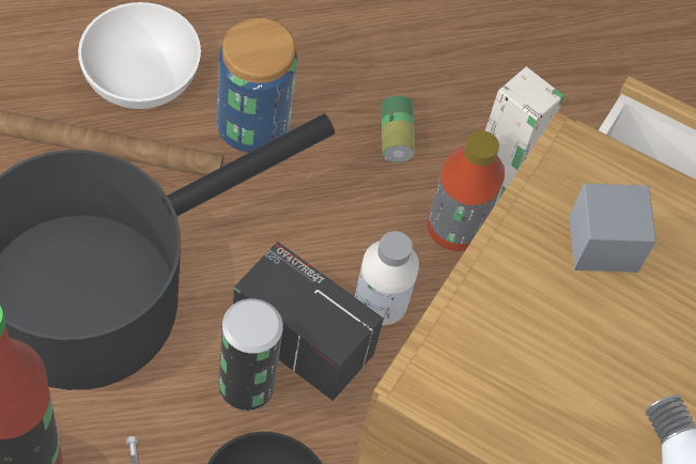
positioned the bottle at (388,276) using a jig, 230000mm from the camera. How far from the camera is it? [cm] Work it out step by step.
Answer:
230000mm can't be right, so I'll go by the picture.
Real span ≈ 5.1 cm
Endpoints: (361, 269), (414, 284)
Span in the image = sqrt((414 - 361)^2 + (284 - 269)^2) = 55 px
Focal length ≈ 1460 px
Depth = focal length * real span / span in the image = 1460 * 5.1 / 55 = 135.4 cm
